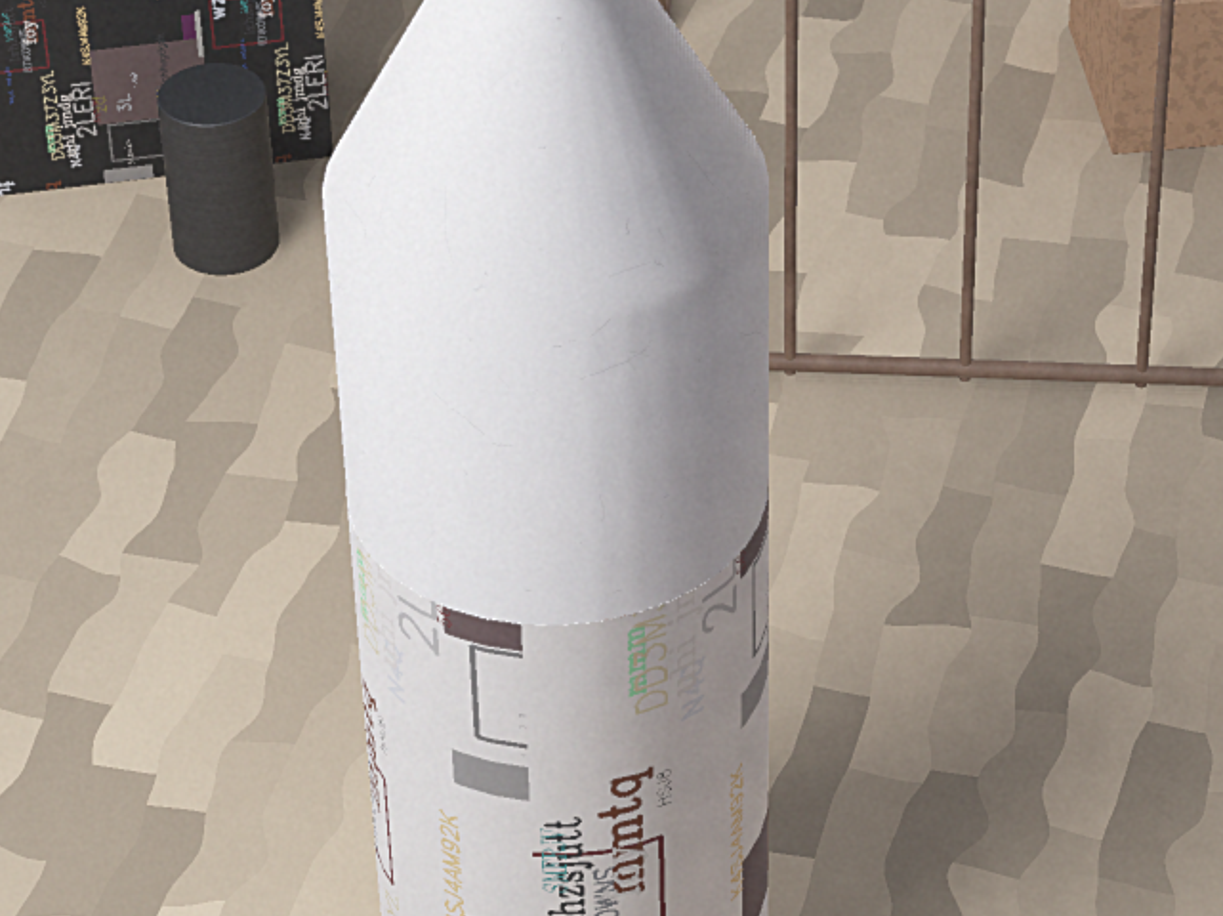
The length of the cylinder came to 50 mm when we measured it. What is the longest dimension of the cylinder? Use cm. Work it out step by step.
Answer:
Actual size ≈ 5.0 cm (as stated)
There's nothing to calculate: the length is 5.0 cm.
